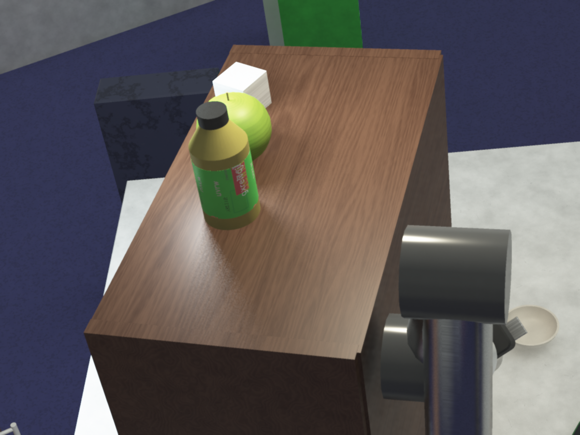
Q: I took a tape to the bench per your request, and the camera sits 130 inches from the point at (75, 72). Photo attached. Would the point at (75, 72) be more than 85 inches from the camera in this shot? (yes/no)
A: Yes
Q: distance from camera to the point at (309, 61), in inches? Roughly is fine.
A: 44 inches from the camera.
